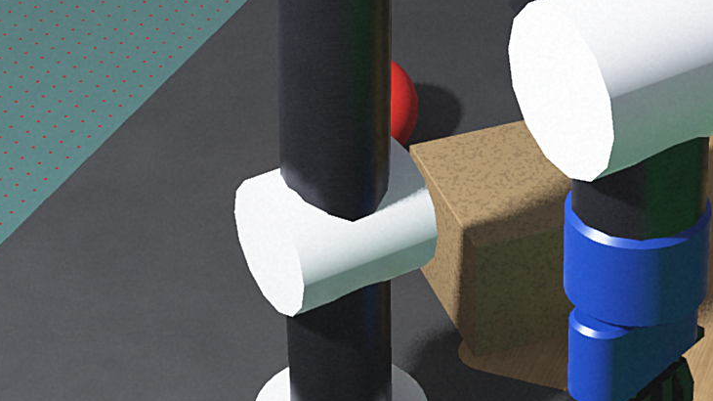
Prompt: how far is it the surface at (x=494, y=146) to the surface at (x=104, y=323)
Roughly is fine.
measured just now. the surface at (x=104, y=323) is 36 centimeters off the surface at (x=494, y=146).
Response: It comes to 36 centimeters.

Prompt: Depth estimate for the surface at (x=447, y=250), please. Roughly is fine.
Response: It's 214 centimeters away.

